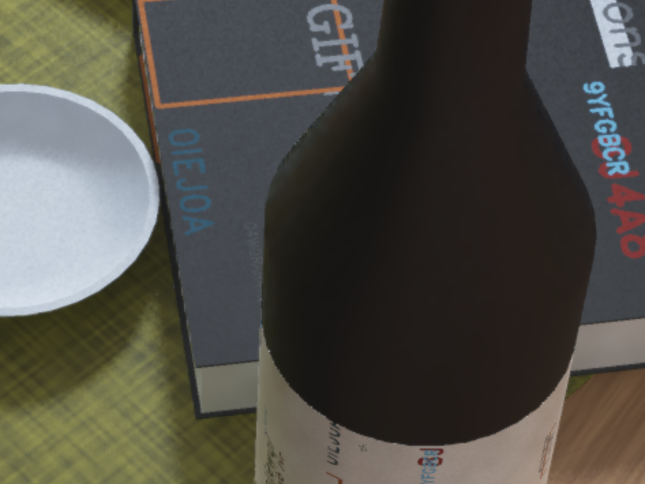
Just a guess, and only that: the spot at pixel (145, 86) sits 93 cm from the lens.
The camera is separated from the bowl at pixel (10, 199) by 80.6 cm.
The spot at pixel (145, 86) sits 84.2 cm from the camera.
